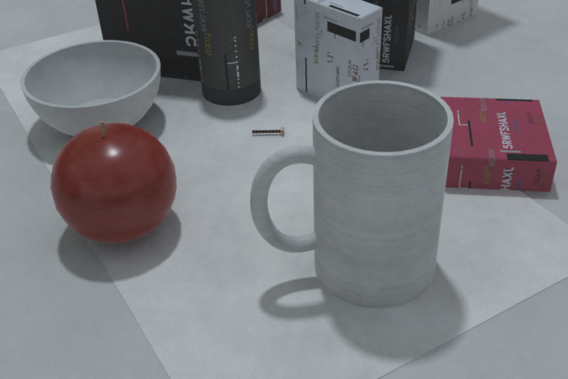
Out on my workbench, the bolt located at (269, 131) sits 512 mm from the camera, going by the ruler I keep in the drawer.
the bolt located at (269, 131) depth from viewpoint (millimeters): 512
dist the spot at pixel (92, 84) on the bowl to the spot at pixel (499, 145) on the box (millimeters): 298
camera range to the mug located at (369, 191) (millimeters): 337
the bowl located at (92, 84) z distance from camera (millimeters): 553
